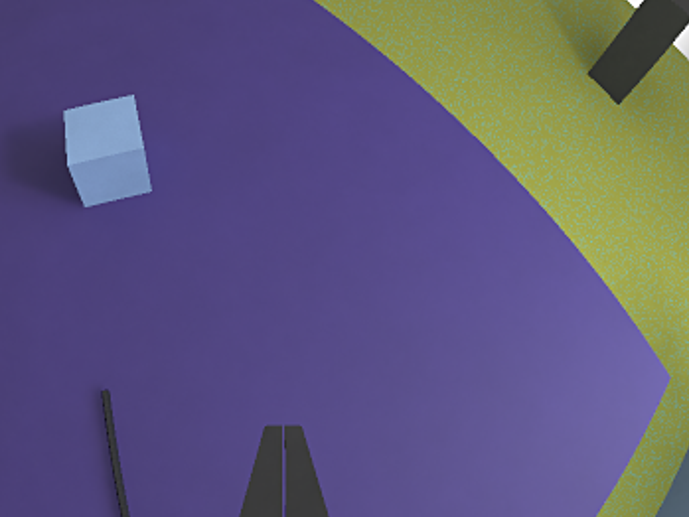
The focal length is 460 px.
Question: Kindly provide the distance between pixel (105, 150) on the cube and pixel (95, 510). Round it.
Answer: Approx. 18 centimeters.

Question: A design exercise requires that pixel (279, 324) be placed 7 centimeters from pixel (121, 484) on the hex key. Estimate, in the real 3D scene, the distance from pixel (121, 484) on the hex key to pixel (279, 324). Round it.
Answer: Approx. 11 centimeters.

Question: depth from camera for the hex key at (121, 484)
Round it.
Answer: Approx. 17 centimeters.

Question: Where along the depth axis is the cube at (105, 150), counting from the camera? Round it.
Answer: Approx. 21 centimeters.

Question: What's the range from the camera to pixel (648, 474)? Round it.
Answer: Approx. 121 centimeters.

